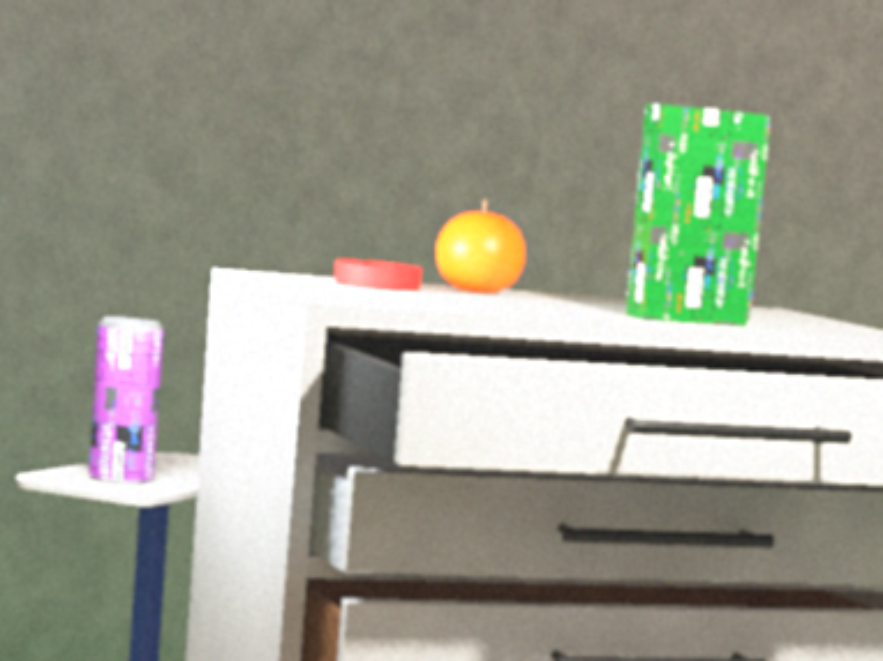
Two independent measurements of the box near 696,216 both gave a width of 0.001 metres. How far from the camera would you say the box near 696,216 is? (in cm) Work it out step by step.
0.001 metres can't be right, so I'll go by the picture.
Real size ~ 9.8 cm
Edge pixels: (637, 211), (759, 223)
Size in pixels = sqrt((759 - 637)**2 + (223 - 211)**2) = 123 px
Focal length ~ 2620 px
Distance = focal length * real size / size in pixels = 2620 * 9.8 / 123 = 208.7 cm
